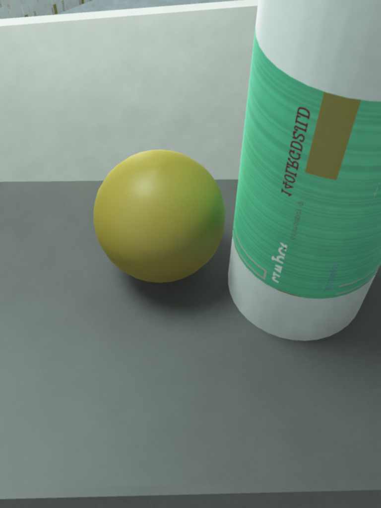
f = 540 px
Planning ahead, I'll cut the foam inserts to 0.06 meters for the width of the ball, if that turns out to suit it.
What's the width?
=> My estimate is 0.07 meters.
